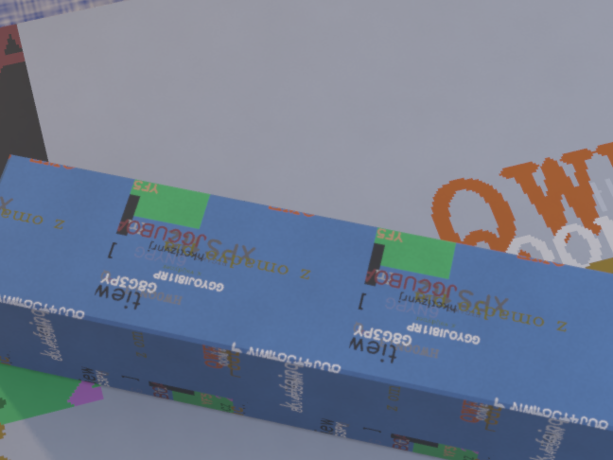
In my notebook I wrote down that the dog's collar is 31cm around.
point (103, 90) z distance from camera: 42.5cm.
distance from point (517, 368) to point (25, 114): 16.5cm.
